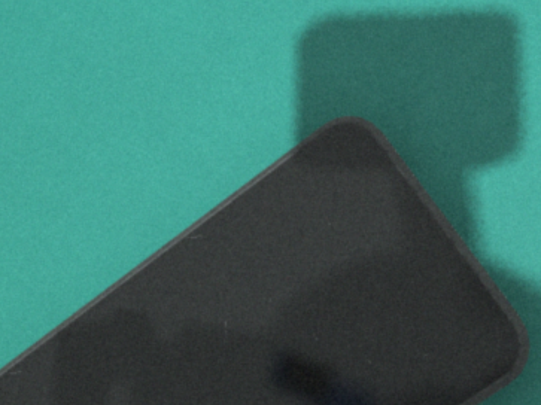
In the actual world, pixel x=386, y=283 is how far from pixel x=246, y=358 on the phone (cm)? Roughly 3.7 centimeters.
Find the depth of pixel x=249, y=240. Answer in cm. Roughly 17.1 centimeters.
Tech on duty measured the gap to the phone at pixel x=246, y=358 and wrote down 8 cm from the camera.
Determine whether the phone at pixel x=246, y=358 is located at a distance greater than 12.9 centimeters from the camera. No.
